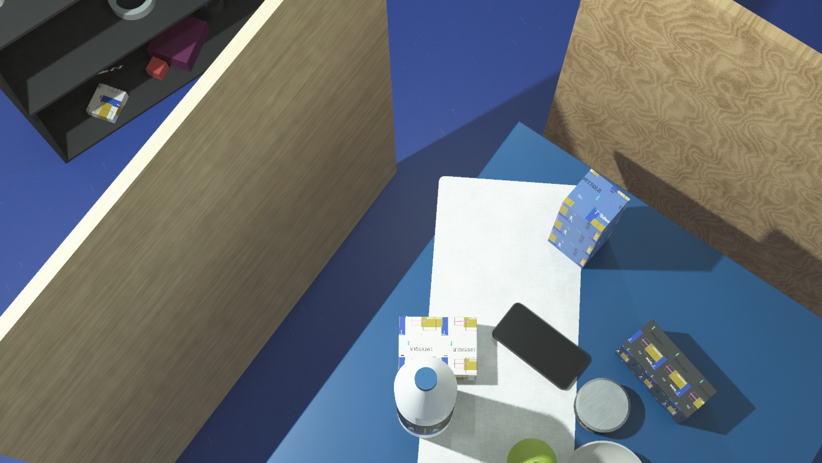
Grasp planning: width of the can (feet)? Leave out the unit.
0.3
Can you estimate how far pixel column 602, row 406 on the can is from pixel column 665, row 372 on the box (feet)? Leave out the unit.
0.4
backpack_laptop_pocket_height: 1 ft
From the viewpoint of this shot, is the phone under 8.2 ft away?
yep
